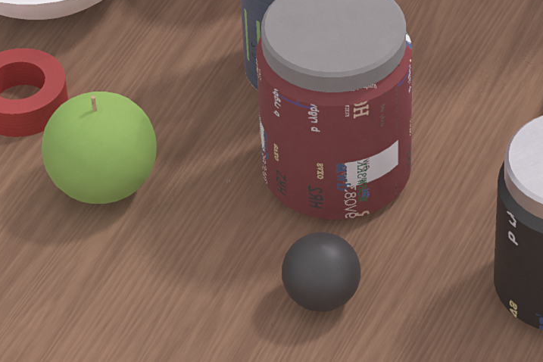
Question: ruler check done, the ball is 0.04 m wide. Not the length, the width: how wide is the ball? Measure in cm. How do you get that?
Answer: Actual size = 4.0 cm, as given
There's nothing to calculate: the width is 4.0 cm.
